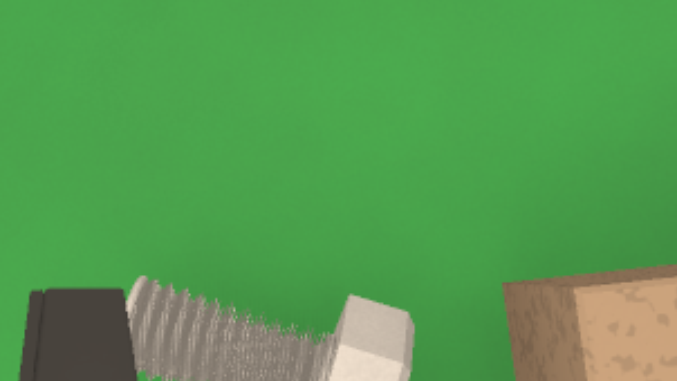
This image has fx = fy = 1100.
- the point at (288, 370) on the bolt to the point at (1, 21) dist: 3.1 inches
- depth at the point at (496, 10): 7.5 inches
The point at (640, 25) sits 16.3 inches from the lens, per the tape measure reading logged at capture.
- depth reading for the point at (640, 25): 16.3 inches
